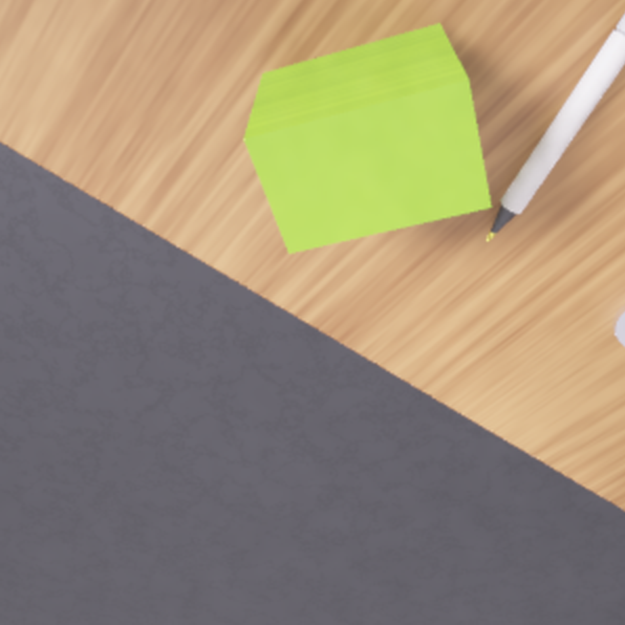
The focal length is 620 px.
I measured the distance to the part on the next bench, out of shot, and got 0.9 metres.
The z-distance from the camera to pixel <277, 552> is 1.688 metres.
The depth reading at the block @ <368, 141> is 0.142 metres.
